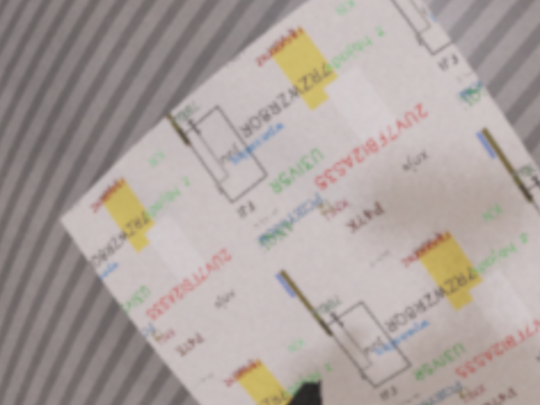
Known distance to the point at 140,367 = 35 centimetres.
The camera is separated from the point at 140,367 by 35 centimetres.
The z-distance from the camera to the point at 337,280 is 28 centimetres.
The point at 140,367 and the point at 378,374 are 16 centimetres apart.
